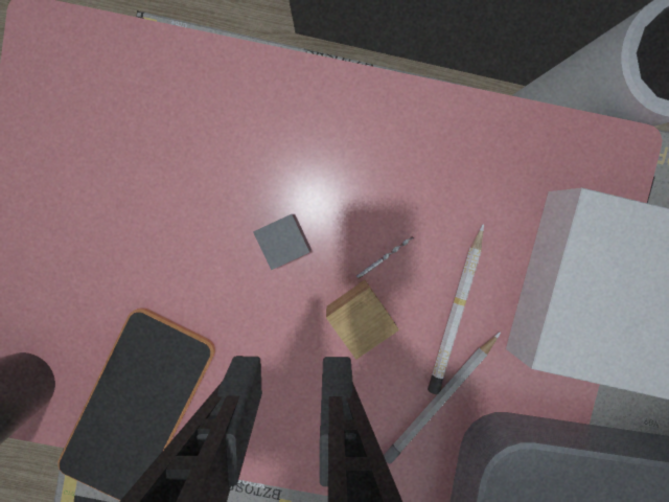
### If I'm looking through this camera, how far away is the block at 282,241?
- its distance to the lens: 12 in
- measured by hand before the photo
12 in.

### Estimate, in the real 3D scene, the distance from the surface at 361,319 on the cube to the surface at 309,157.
5 in.

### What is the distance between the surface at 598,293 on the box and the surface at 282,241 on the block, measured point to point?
9 in.

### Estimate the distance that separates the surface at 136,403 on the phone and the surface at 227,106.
10 in.

